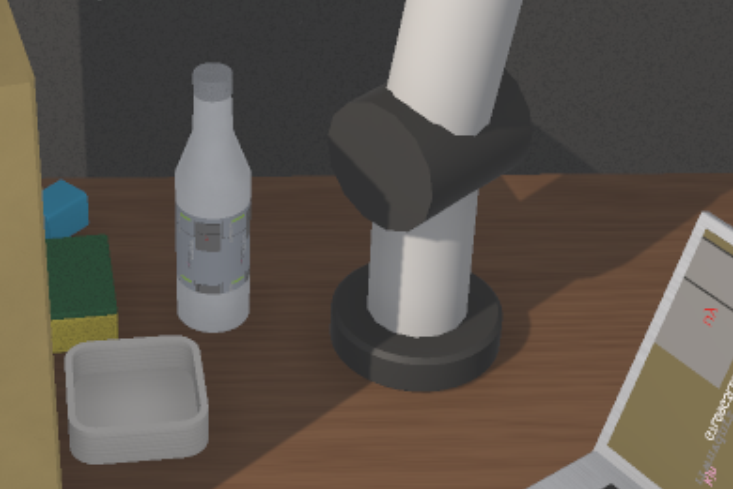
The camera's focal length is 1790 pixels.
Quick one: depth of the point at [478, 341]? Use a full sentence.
The z-distance from the camera to the point at [478, 341] is 1.42 m.
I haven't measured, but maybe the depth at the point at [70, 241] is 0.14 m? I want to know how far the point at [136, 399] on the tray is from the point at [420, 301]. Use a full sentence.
As the crow flies, the point at [136, 399] on the tray to the point at [420, 301] is 0.23 m.
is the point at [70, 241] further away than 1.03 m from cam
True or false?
True.
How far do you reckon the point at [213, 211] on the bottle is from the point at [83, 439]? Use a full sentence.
Between the point at [213, 211] on the bottle and the point at [83, 439], the distance is 0.2 m.
